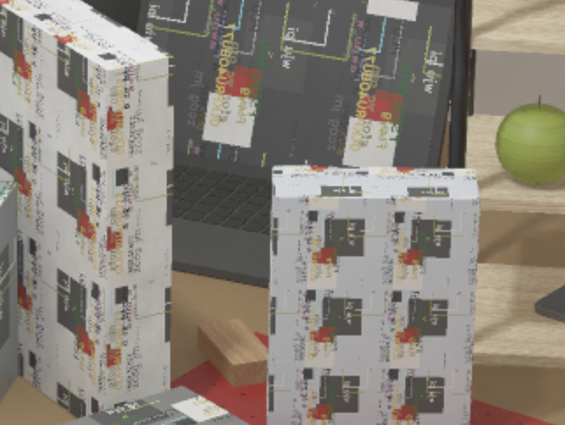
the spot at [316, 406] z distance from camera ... 3.09 metres
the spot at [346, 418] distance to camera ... 3.1 metres
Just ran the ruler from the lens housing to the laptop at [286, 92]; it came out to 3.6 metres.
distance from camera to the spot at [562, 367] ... 3.28 metres
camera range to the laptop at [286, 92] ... 3.6 metres
